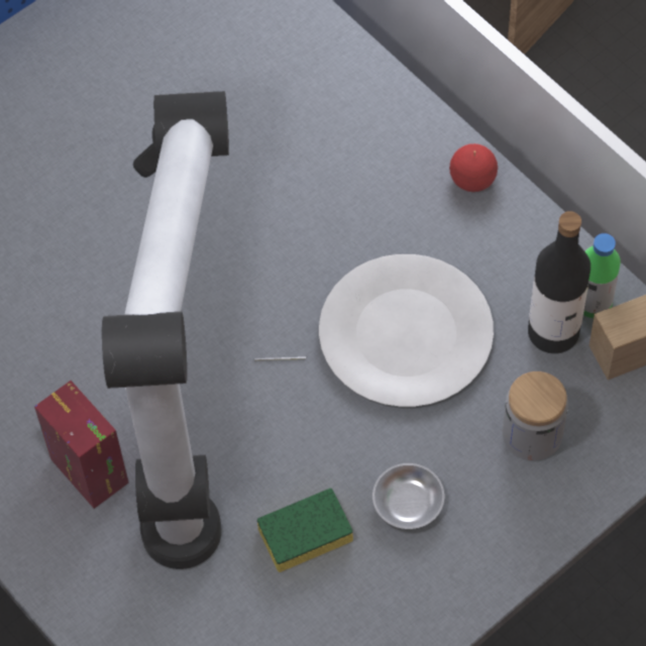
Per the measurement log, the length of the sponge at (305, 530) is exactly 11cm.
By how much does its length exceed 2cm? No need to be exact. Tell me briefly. That comes to 9cm.
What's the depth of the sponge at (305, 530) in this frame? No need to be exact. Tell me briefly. The depth of the sponge at (305, 530) is 274cm.
